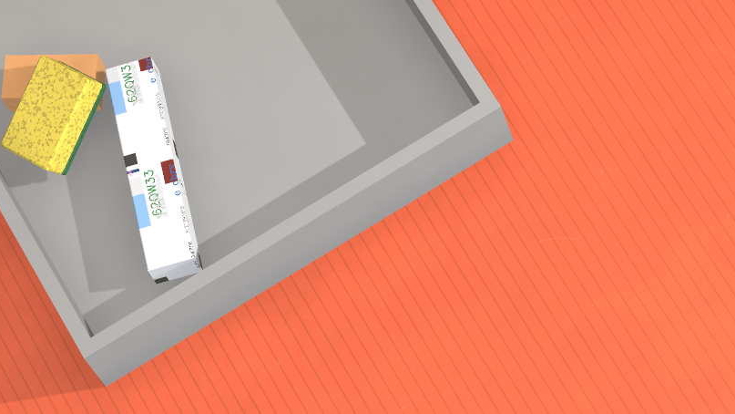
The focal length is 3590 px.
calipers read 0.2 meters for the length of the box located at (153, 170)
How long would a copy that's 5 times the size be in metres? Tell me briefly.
It works out to 1 meter.
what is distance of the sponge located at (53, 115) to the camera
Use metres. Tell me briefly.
3.1 meters.
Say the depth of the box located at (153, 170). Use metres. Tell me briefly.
The camera is 3.1 meters from the box located at (153, 170).
